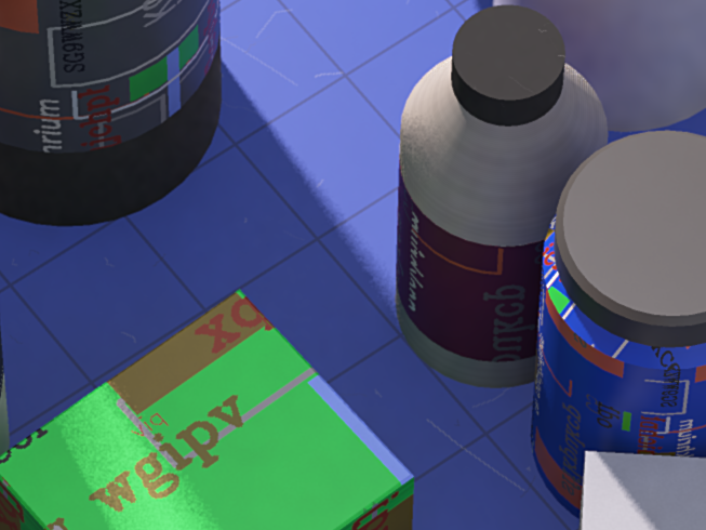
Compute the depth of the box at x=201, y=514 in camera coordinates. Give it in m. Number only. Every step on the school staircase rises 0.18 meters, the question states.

1.56

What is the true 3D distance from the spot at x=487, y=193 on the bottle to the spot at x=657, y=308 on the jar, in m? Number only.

0.07

